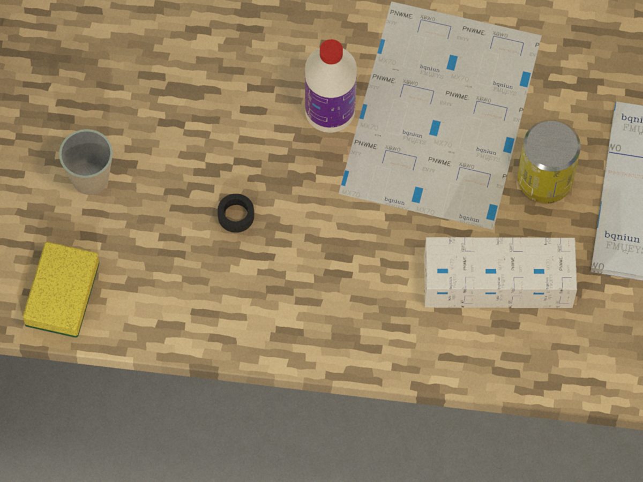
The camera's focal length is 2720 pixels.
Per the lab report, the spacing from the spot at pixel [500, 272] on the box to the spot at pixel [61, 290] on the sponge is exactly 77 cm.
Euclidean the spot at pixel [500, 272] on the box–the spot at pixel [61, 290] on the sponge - 77 cm.
